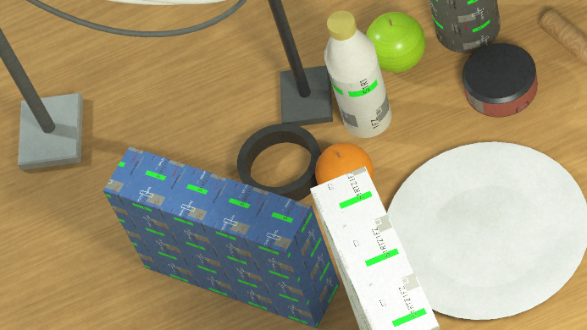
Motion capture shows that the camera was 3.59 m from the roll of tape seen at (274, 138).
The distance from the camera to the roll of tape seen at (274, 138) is 3.59 m.
